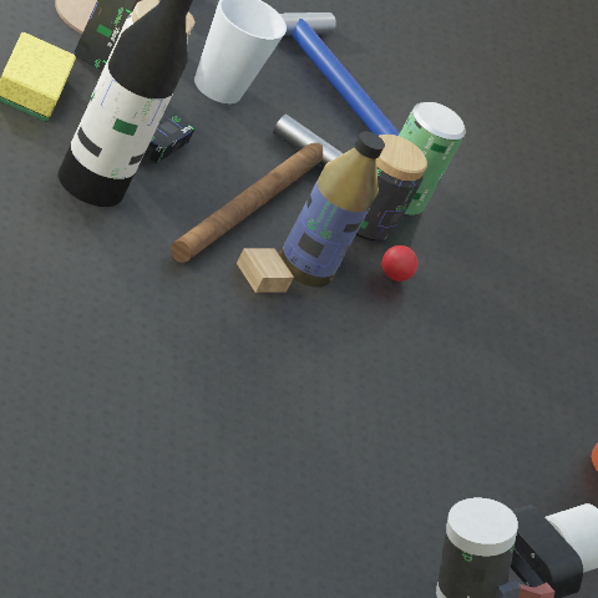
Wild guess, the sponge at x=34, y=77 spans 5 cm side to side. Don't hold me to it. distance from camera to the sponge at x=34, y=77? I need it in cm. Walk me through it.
True size ≈ 6.4 cm
Opposite edges: (7, 65), (61, 89)
Size in pixels = √((61 − 7)² + (89 − 65)²) = 59 px
Focal length ≈ 3080 px
Depth = focal length × true size / size in pixels = 3080 × 6.4 / 59 = 334.1 cm
